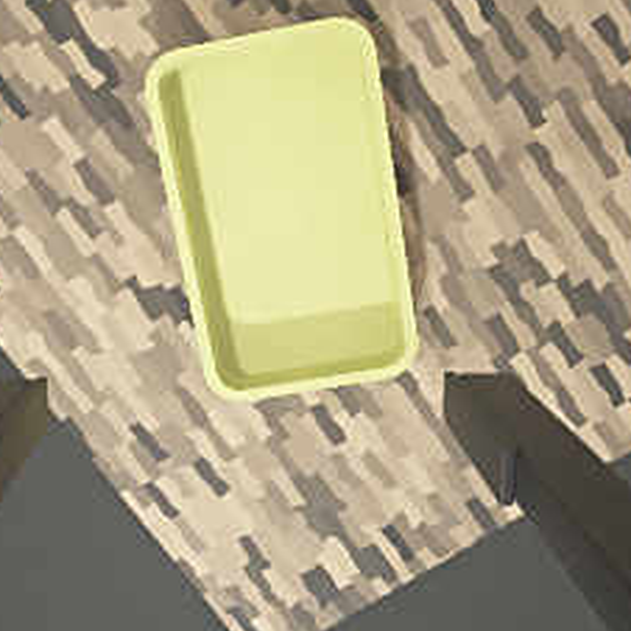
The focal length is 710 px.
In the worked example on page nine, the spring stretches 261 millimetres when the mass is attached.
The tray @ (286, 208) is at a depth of 456 millimetres.
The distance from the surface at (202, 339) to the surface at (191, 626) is 1054 millimetres.
